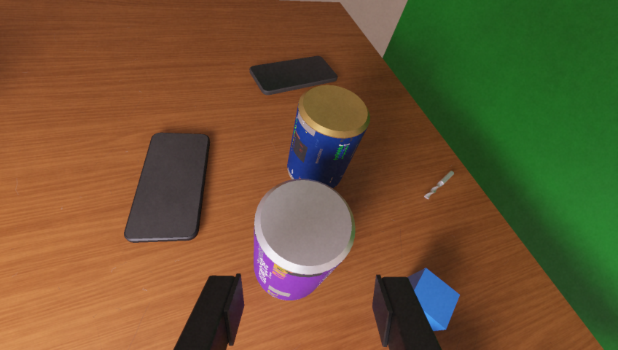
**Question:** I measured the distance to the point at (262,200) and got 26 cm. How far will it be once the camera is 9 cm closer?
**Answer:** It works out to 17 cm.

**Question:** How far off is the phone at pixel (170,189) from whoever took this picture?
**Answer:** It's 39.1 cm away.

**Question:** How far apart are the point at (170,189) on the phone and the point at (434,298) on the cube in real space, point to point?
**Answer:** Straight line: 39 cm.

